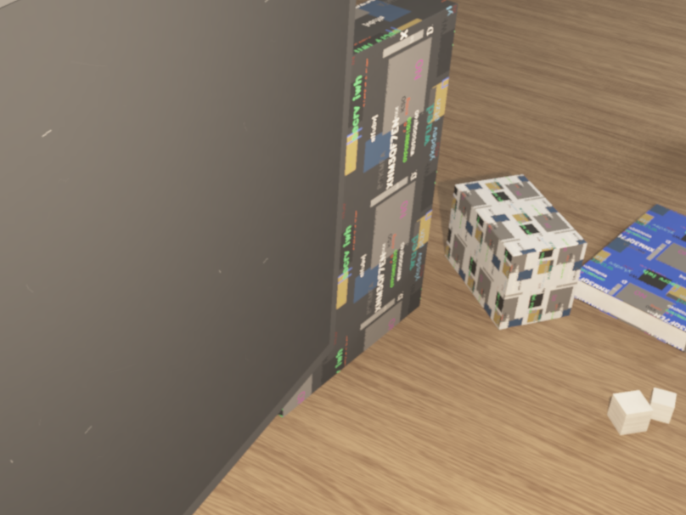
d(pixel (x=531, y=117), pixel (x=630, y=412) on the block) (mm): 526
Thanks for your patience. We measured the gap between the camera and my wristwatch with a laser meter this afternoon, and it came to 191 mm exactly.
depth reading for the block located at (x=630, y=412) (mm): 786
